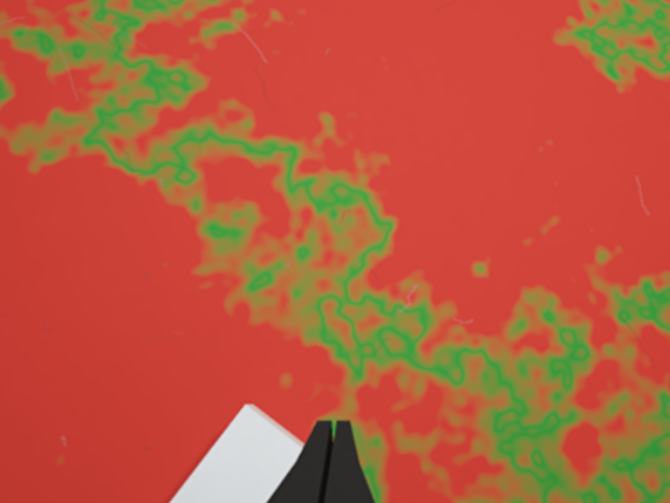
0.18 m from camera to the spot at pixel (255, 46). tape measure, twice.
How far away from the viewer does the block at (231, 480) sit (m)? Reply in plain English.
That's 0.13 m.
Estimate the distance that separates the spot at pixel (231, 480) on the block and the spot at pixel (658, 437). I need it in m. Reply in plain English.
I get 0.12 m.
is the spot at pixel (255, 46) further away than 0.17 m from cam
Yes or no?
Yes
